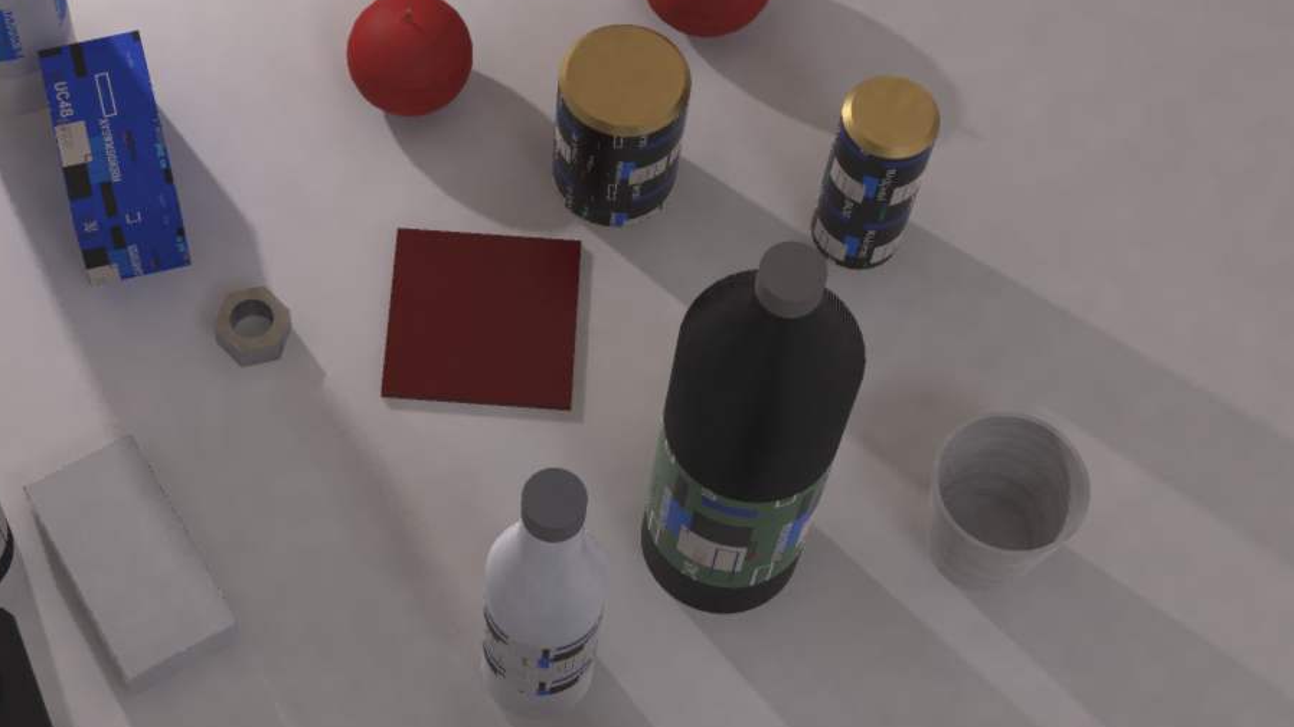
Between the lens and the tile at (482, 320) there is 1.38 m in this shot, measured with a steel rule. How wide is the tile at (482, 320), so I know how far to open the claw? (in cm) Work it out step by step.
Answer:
Depth ≈ 138.0 cm (as stated)
Edges: (389, 312), (576, 325)
Span in pixels = sqrt((576 - 389)^2 + (325 - 312)^2) = 187 px
Focal length ≈ 2400 px
Physical span = depth * span in pixels / focal length = 138.0 * 187 / 2400 = 10.8 cm
